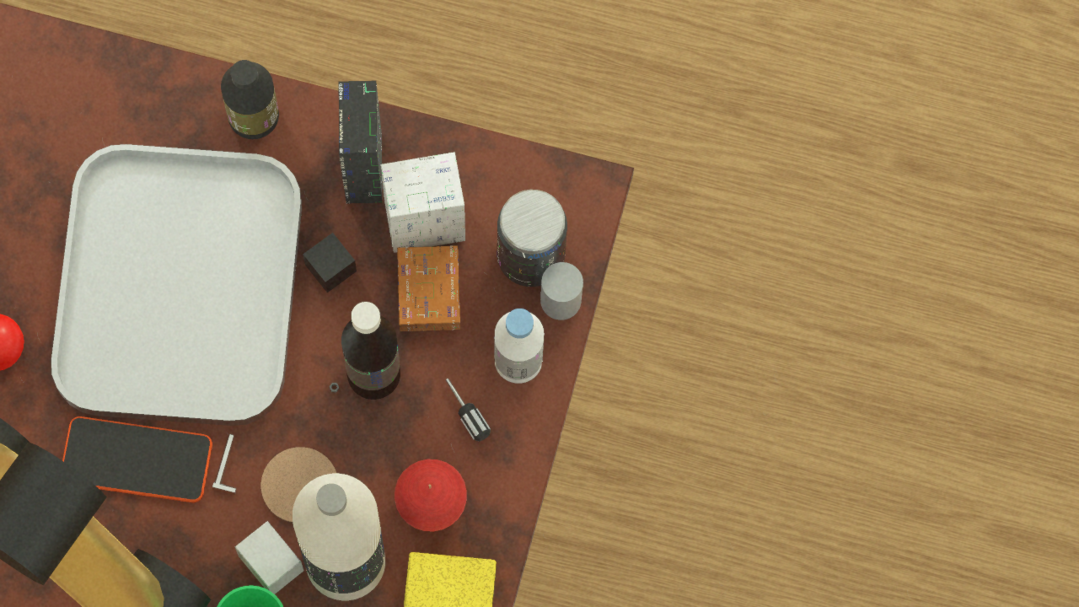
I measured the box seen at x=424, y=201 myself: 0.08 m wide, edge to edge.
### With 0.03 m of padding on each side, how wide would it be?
0.14 m

